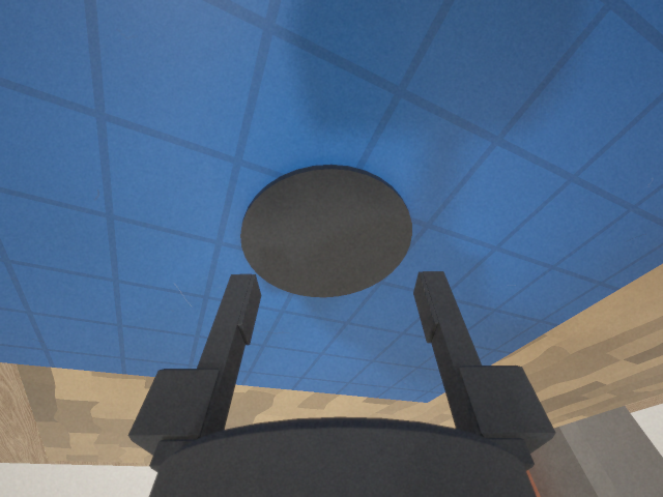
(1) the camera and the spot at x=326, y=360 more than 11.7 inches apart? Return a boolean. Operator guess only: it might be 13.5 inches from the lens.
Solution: False
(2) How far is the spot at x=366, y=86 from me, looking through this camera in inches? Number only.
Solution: 4
